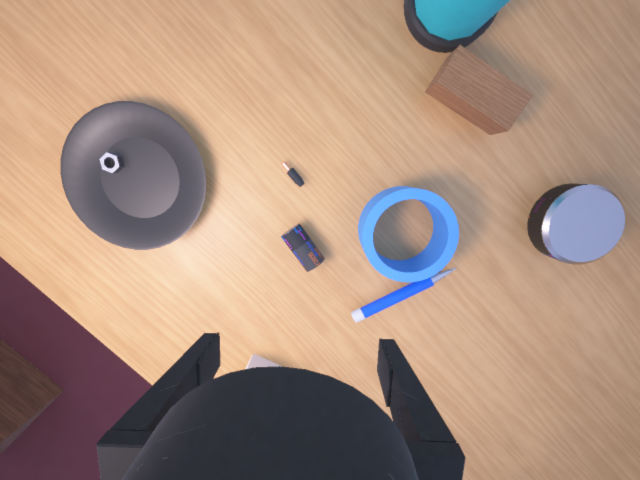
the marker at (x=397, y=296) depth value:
38.4cm
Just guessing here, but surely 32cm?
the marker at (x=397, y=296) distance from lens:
38.4cm
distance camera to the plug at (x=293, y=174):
36.1cm
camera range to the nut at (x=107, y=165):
36.3cm
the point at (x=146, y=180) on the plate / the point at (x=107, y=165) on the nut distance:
4.2cm
